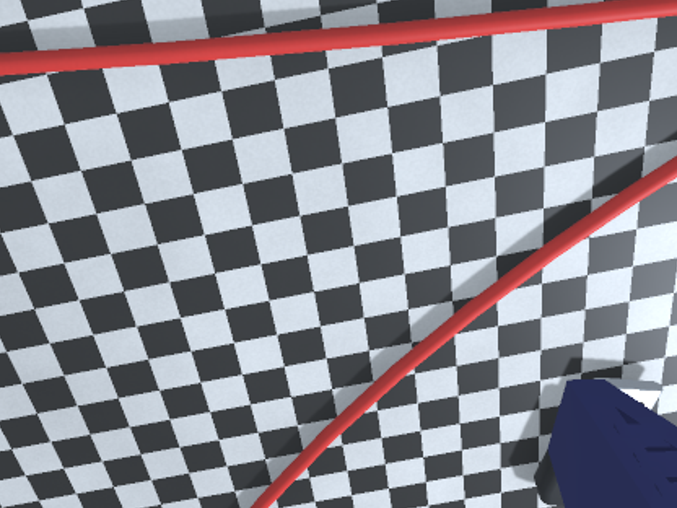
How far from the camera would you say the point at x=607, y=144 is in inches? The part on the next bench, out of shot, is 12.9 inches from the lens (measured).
8 inches

